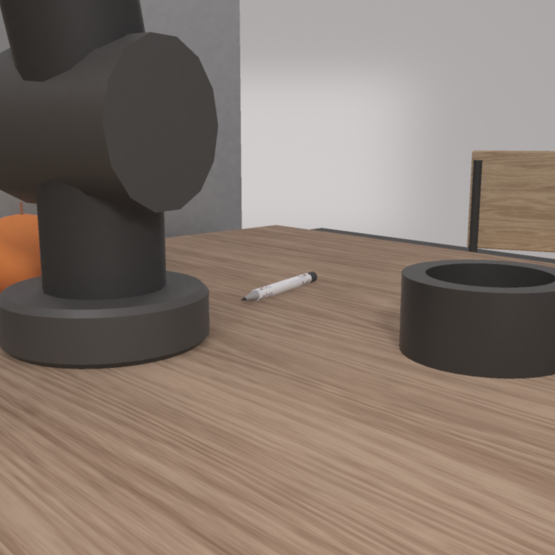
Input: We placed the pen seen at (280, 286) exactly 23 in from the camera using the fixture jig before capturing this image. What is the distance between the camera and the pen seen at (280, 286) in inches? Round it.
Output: 23 in.
